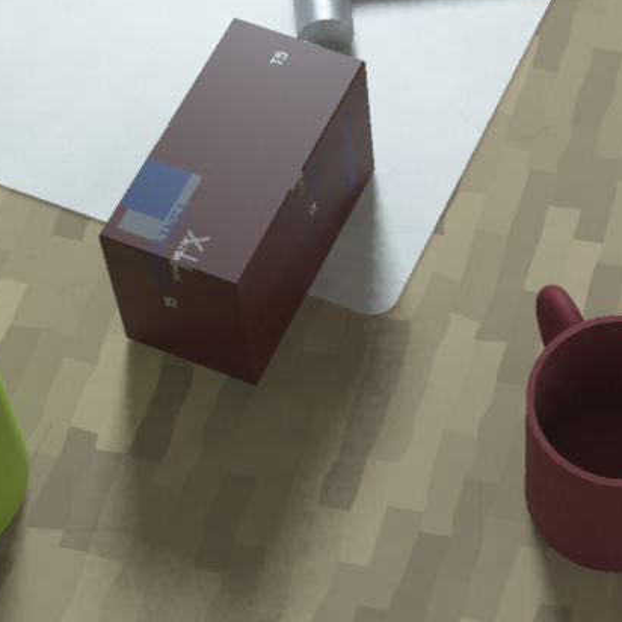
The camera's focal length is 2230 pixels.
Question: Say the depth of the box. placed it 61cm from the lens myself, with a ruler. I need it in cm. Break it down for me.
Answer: Distance = 61.0 cm, as given
No estimate is needed, so the answer is 61.0 cm.
